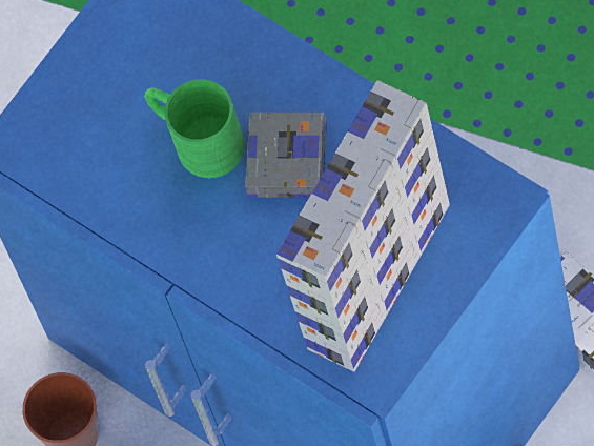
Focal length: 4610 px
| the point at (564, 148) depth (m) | 5.9 |
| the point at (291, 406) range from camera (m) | 4.7 |
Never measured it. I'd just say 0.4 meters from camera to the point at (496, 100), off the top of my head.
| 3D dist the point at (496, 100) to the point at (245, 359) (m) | 1.3 |
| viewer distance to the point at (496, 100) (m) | 5.9 |
